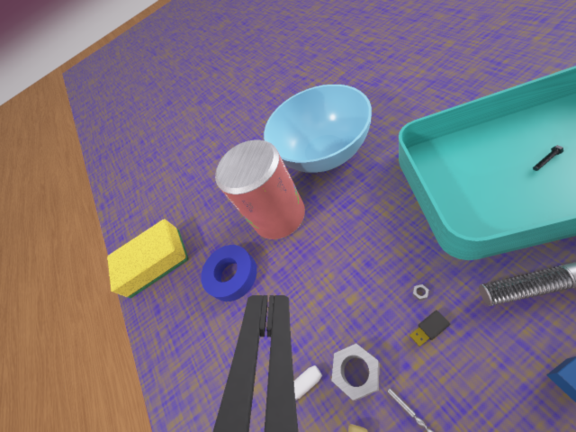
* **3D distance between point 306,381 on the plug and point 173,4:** 1.29 metres
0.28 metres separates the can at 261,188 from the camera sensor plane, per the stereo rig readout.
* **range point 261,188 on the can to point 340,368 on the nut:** 0.18 metres
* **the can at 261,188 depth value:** 0.28 metres
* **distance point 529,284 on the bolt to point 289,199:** 0.22 metres
